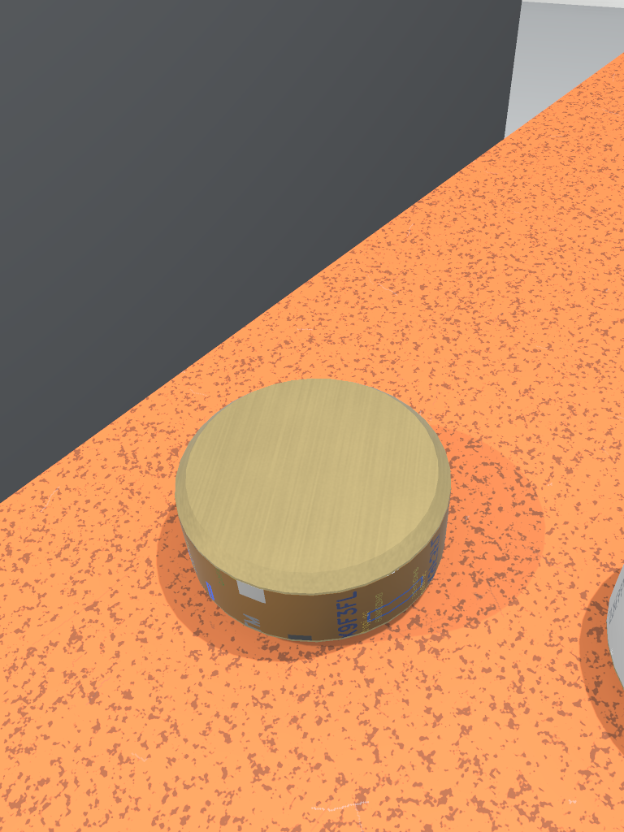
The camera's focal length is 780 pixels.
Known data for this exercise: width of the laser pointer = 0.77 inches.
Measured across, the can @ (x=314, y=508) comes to 3.1 inches.
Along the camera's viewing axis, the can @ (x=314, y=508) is 9 inches out.
